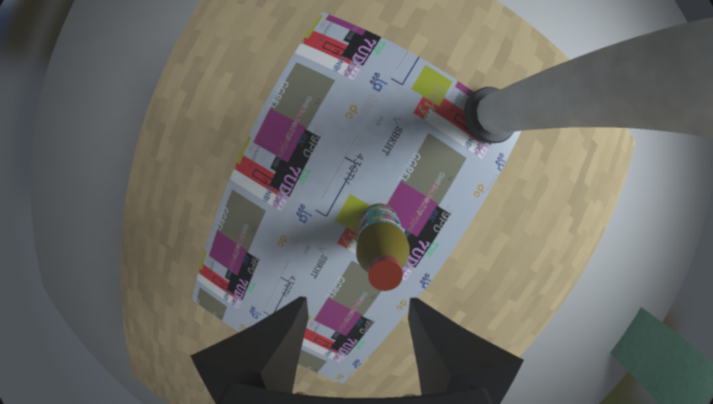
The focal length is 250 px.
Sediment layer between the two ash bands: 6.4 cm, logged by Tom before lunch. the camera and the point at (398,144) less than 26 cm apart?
no
